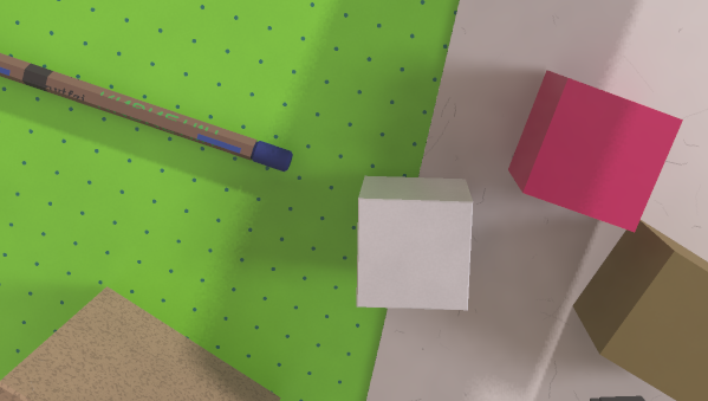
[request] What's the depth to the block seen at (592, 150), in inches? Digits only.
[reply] 9.1
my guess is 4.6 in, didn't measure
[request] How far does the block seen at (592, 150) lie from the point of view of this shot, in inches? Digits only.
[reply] 9.1
